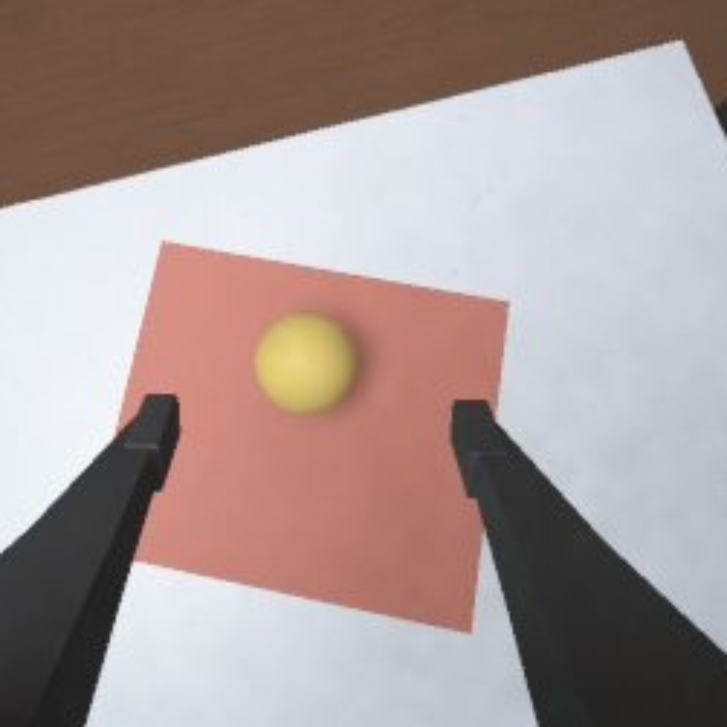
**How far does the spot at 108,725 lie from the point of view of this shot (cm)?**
Somewhere near 49 cm.

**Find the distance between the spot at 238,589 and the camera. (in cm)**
The depth is 50 cm.

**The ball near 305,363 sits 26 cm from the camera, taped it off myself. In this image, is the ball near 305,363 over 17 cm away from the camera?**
Yes.

